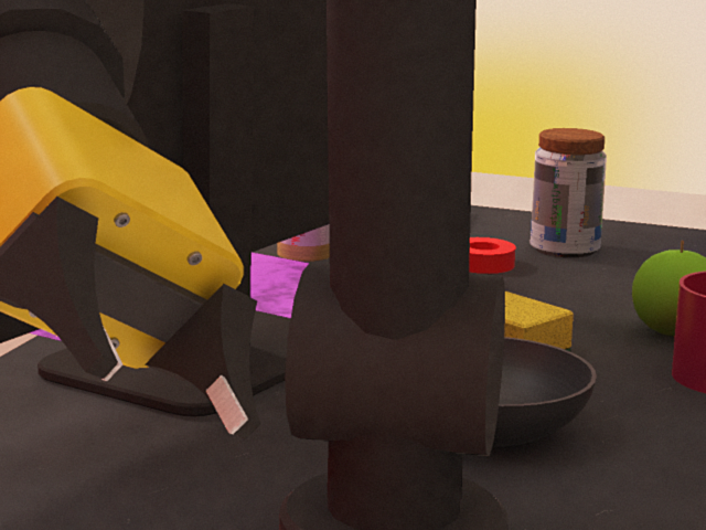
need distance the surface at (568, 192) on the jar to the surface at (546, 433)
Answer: 0.525 metres
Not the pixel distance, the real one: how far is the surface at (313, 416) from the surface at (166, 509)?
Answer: 0.174 metres
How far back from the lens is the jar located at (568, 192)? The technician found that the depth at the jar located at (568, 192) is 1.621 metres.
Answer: 1.621 metres
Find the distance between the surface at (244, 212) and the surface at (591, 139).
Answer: 0.465 metres
